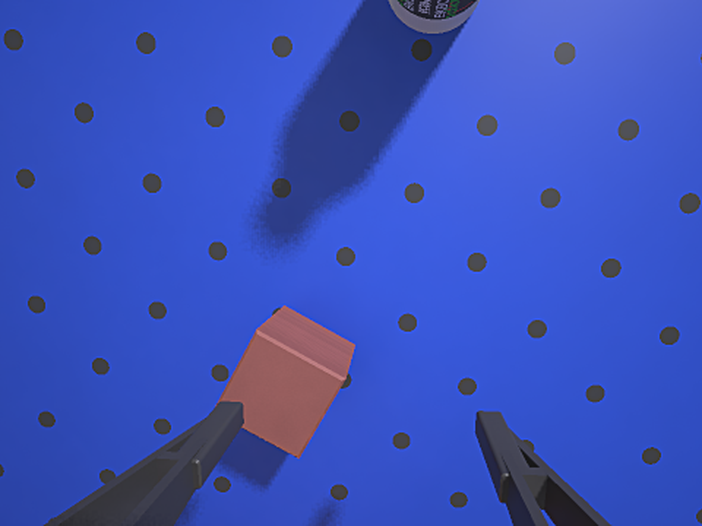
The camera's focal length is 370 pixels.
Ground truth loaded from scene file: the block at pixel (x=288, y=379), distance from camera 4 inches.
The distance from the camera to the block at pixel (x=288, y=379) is 4 inches.
